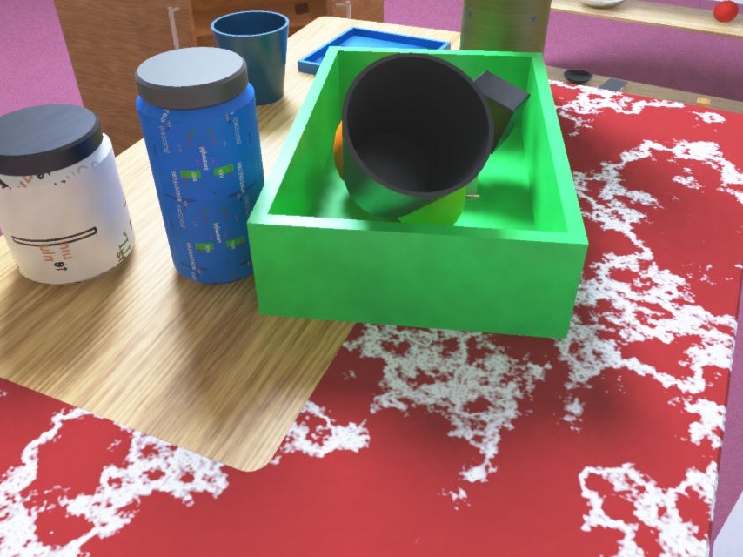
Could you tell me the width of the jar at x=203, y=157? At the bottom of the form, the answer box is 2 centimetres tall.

Around 7 centimetres.

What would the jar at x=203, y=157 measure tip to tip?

Around 15.8 centimetres.

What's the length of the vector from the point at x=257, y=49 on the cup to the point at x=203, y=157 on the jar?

Around 29.6 centimetres.

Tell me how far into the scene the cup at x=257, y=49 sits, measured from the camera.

Around 66.3 centimetres.

